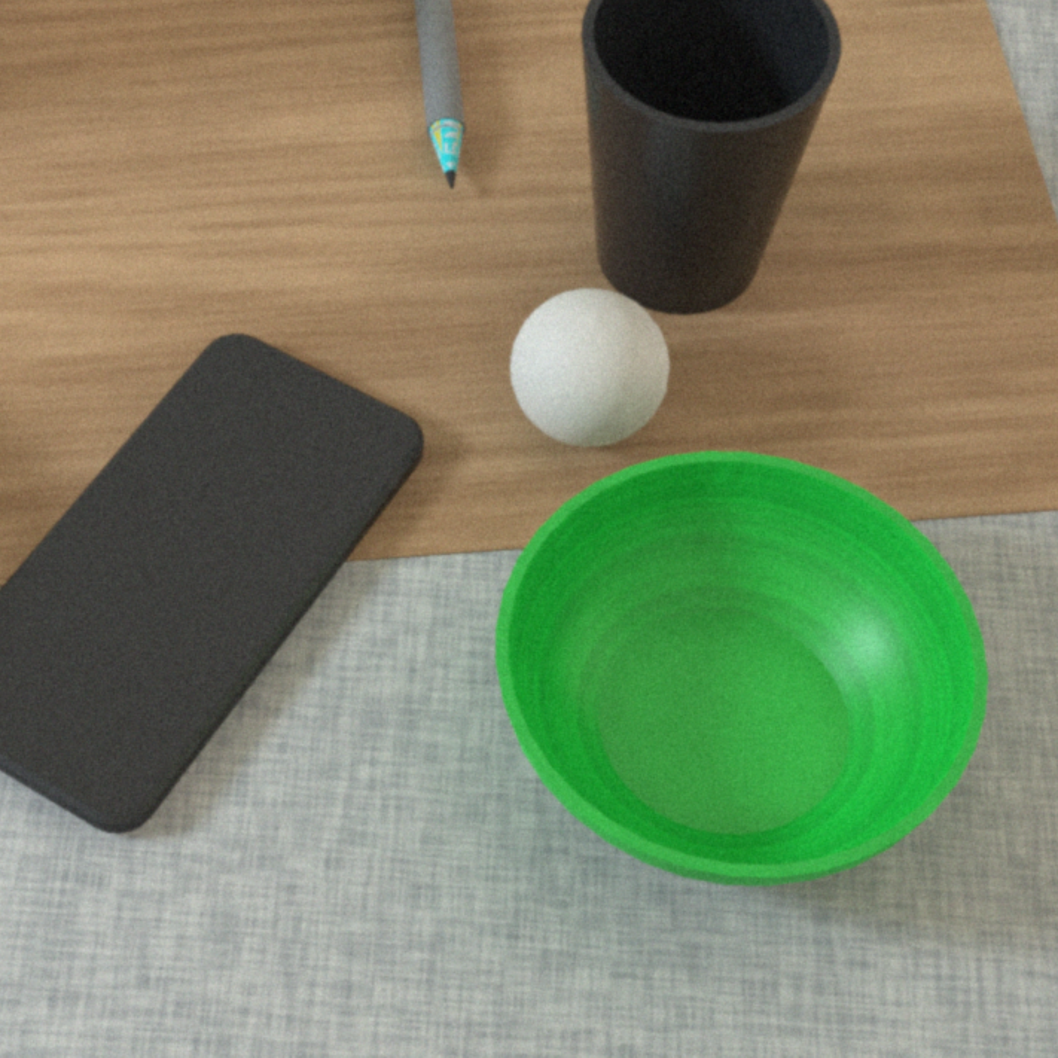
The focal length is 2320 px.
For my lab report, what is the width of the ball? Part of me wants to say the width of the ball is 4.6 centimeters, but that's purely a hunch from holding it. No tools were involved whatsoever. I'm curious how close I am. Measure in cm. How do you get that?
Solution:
Distance ≈ 60.2 cm
Edges: (534, 422), (645, 312)
Span in pixels = sqrt((645 - 534)^2 + (422 - 312)^2) = 156 px
Physical span = distance * span in pixels / focal length = 60.2 * 156 / 2320 = 4.0 cm
